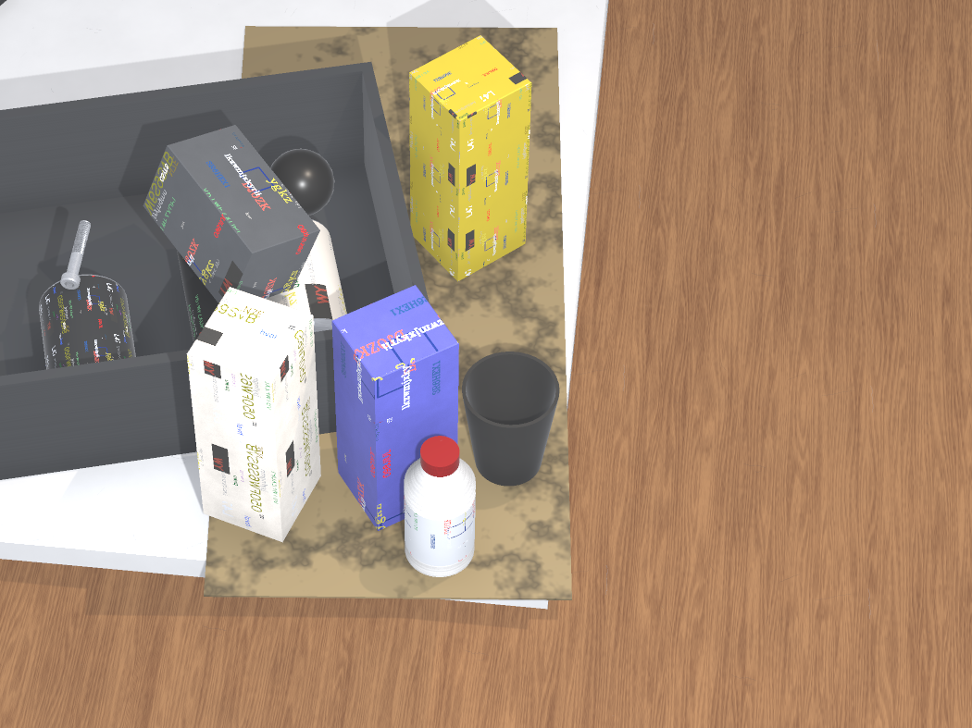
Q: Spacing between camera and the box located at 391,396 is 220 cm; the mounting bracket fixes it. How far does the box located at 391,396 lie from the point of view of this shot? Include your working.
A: Distance from the camera ≈ 220.0 cm (as stated)
No estimate is needed, so the answer is 220.0 cm.
